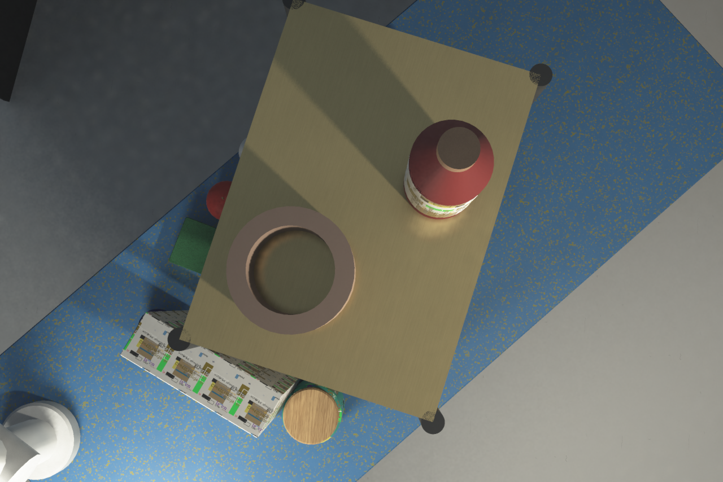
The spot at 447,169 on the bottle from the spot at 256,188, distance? Roughly 22.9cm in a straight line.
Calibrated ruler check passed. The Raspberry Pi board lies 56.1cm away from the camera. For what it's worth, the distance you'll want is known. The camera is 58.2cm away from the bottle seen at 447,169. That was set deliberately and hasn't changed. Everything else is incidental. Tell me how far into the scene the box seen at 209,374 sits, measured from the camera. It's 97.7cm away.
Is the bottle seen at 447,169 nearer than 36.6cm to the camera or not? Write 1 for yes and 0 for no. 0
